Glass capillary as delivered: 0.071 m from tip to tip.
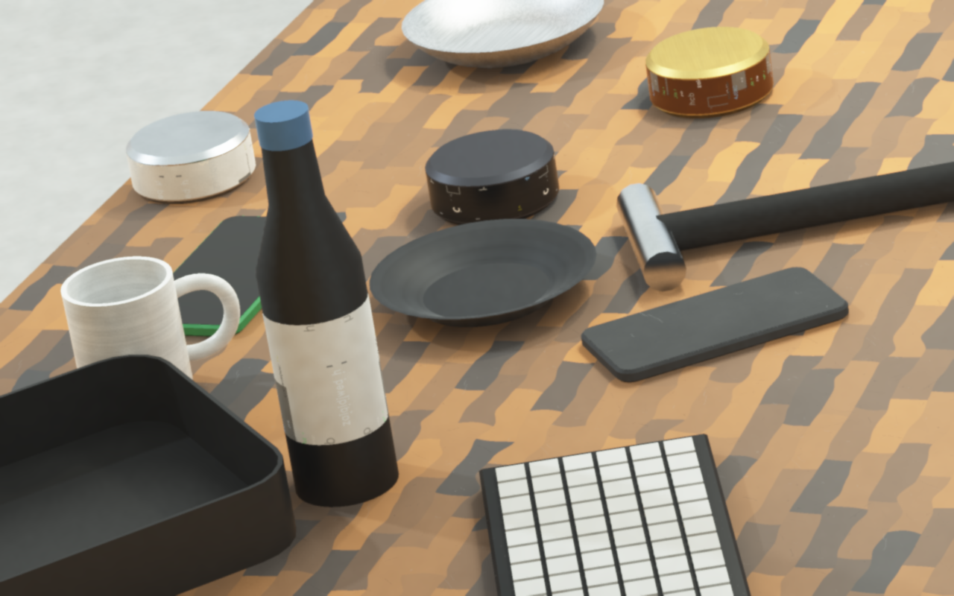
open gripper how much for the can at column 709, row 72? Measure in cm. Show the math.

Distance from the camera ~ 263.4 cm
Opposite edges: (648, 80), (771, 65)
Size in the image = sqrt((771 - 648)**2 + (80 - 65)**2) = 124 px
Focal length ~ 3890 px
True size = distance from the camera * size in the image / focal length = 263.4 * 124 / 3890 = 8.4 cm
